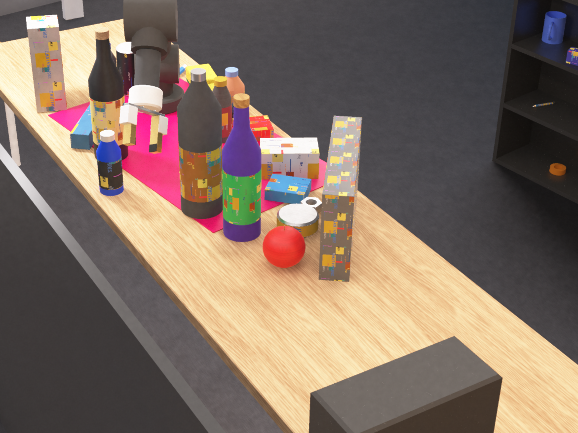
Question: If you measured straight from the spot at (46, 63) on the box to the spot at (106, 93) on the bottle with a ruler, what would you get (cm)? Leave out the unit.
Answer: 30.9

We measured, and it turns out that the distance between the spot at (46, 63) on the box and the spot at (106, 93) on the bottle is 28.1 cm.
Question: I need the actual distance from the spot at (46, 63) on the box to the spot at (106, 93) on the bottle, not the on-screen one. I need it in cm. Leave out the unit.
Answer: 28.1

